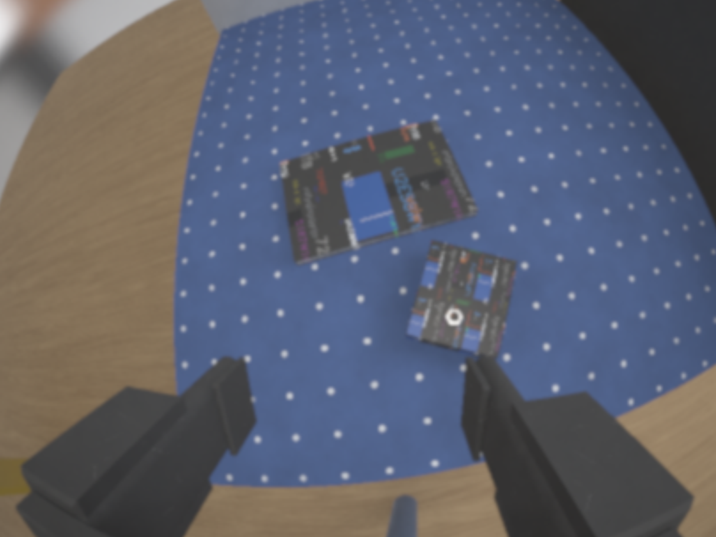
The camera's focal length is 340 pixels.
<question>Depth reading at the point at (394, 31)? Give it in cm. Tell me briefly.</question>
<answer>Somewhere near 48.6cm.</answer>
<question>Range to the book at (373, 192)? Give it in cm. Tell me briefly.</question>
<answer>That's 37.1cm.</answer>
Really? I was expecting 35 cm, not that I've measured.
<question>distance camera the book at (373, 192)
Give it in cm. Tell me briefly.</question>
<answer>37.1cm.</answer>
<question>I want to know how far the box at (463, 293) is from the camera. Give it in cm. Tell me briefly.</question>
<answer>It's about 29.7cm away.</answer>
